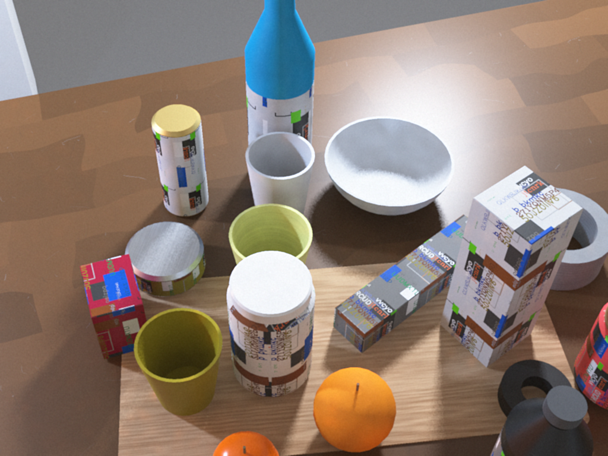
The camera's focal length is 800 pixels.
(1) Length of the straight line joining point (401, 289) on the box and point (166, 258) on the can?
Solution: 25.3 cm
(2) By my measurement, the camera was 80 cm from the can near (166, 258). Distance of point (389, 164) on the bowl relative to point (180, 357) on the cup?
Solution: 35.2 cm
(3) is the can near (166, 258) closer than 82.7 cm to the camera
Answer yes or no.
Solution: yes
